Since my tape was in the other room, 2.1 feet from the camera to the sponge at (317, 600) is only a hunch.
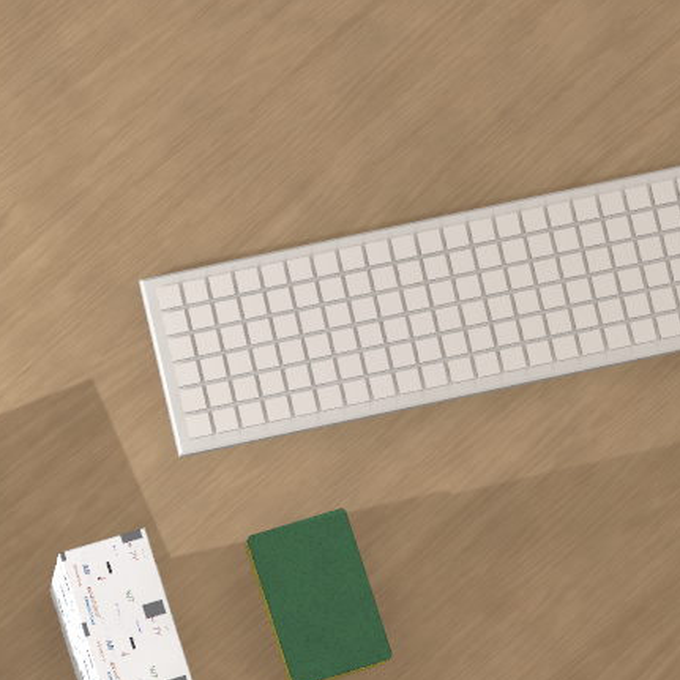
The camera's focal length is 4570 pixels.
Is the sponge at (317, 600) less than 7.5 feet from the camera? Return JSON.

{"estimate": false}

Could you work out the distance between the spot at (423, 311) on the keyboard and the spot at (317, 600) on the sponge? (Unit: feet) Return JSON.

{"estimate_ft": 0.7}

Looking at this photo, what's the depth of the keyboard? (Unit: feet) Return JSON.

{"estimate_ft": 10.6}

